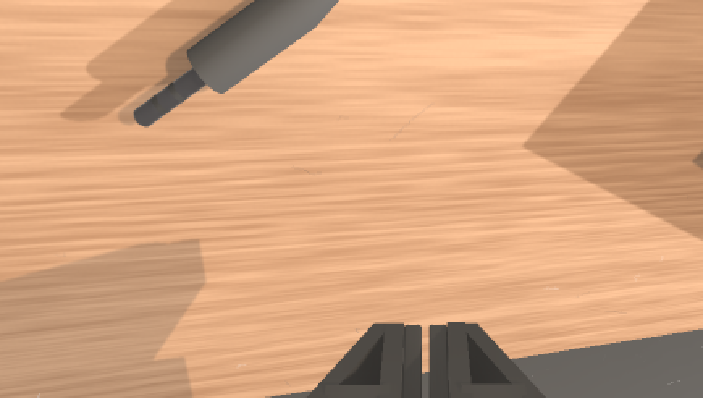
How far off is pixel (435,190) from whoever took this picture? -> around 0.148m
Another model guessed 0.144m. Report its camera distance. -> around 0.148m
